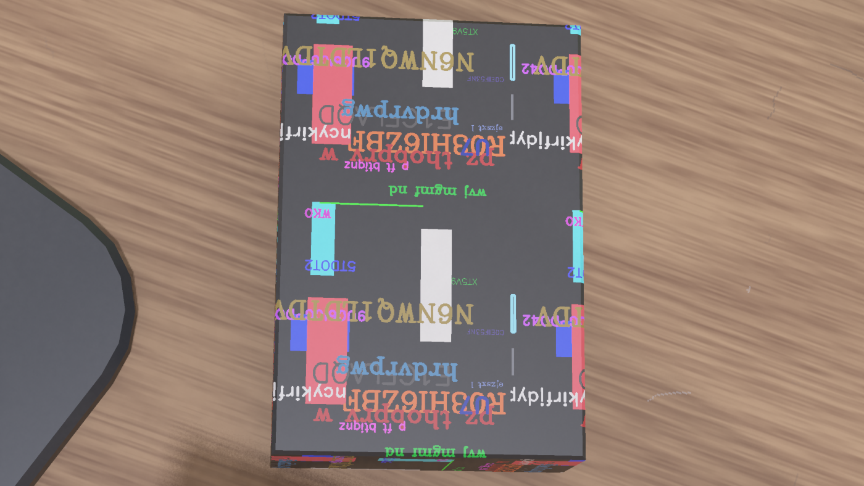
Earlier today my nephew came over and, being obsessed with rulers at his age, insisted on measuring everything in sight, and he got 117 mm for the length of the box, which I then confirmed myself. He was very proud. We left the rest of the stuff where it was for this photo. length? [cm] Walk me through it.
Actual size ~ 11.7 cm (from the question)
So the length is 11.7 cm.
